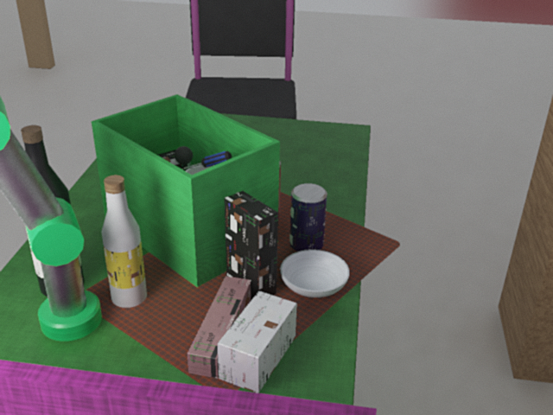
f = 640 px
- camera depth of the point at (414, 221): 265 cm
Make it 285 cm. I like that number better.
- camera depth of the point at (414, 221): 265 cm
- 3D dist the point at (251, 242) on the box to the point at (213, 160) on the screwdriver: 18 cm
